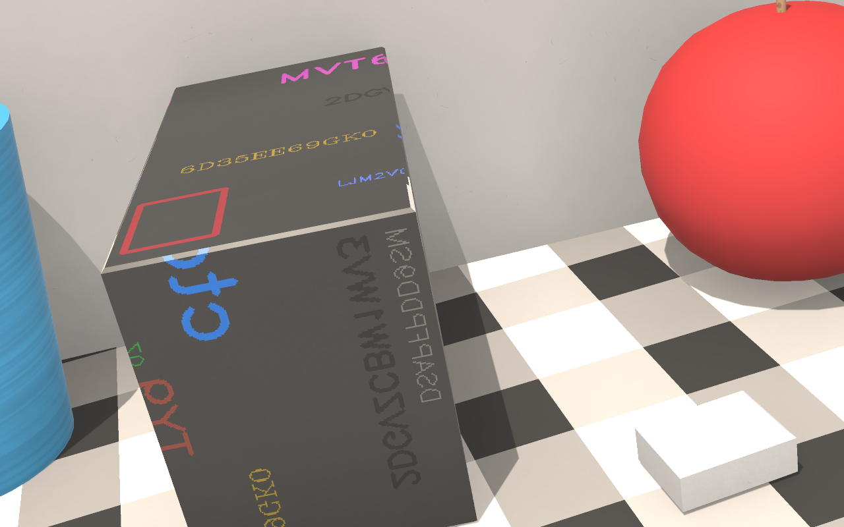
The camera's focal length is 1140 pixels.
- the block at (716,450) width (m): 0.03
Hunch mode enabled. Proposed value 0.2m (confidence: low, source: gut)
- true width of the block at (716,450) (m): 0.03
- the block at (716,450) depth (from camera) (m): 0.25
